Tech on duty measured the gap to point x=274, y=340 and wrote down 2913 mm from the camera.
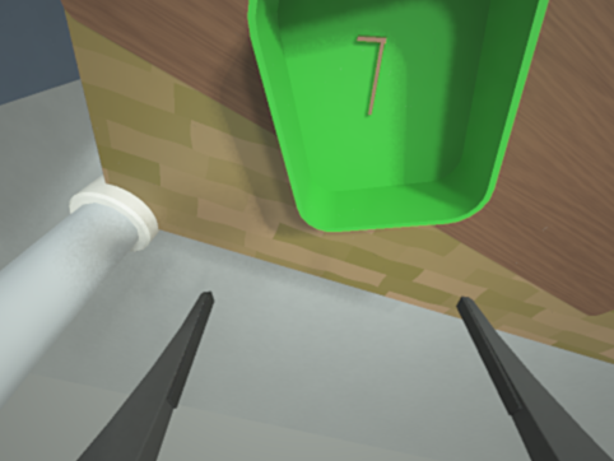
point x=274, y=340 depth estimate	2913 mm
